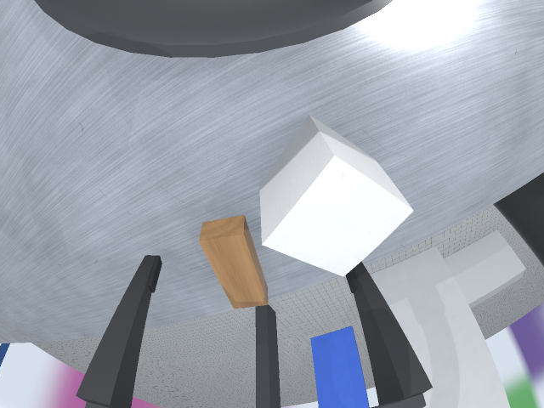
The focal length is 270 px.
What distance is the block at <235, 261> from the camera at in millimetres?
Around 120 mm.
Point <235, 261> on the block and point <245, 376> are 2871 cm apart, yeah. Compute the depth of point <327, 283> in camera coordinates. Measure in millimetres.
Approximately 1431 mm.
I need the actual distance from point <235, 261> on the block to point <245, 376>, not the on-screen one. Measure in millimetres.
About 2871 mm, going by the photo. Is 2871 cm a typo?
